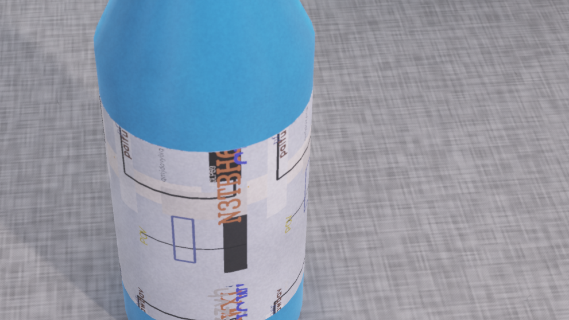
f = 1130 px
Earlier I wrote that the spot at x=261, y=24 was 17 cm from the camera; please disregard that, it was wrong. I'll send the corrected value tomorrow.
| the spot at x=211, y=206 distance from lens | 26 cm |
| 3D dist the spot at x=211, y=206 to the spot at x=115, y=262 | 8 cm |
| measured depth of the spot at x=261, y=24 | 24 cm |
